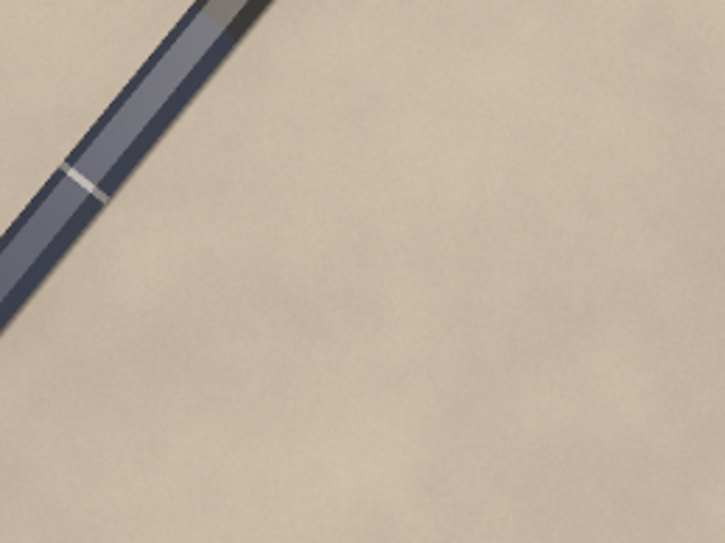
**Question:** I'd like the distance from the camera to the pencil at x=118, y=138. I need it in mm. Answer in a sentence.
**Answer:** That's 288 millimeters.

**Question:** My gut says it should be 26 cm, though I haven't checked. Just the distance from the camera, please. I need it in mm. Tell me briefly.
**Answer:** Depth: 288 millimeters.

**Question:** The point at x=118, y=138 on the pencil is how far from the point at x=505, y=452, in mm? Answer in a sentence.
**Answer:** My estimate is 90 millimeters.

